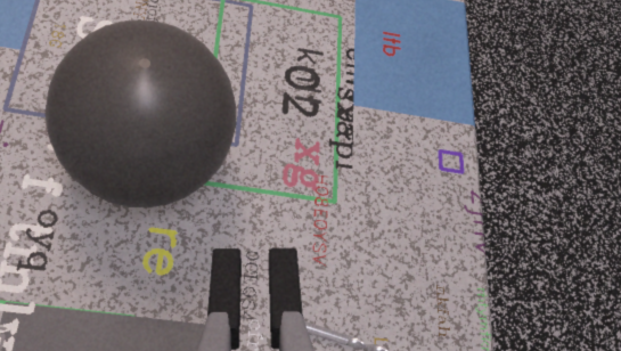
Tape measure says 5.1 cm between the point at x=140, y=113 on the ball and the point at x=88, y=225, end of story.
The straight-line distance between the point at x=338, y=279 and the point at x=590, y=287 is 70.2 cm.
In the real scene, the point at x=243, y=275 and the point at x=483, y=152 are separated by 70.4 cm, point to point.
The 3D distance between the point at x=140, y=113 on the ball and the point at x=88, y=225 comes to 5.1 cm.
